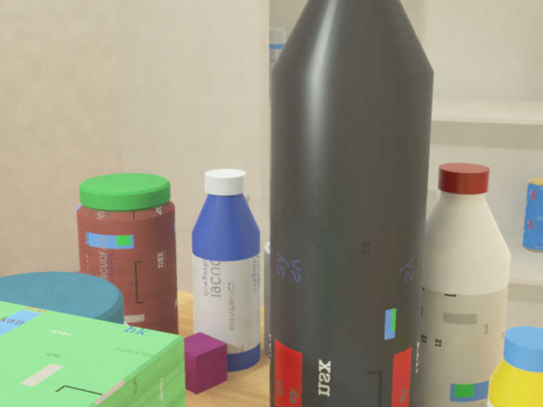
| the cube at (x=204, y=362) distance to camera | 54 centimeters |
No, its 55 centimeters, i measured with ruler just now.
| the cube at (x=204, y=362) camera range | 55 centimeters |
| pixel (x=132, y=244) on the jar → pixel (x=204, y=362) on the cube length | 10 centimeters |
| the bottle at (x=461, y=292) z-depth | 46 centimeters |
